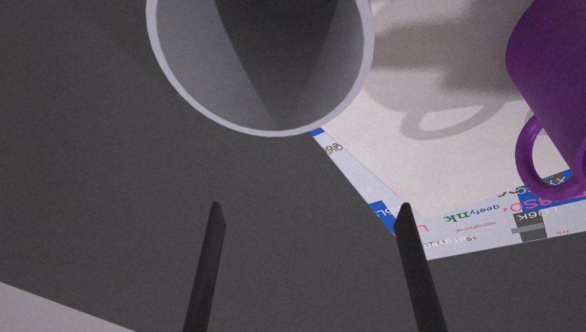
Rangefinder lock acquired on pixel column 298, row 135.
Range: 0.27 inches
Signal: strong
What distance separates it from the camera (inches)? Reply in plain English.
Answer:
It looks closer to 54.2 inches, so I'd double-check that 0.27 inches.
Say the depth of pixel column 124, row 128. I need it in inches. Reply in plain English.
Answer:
Depth: 57.2 inches.
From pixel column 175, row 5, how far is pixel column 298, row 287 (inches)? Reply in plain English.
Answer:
104.9 inches or so.
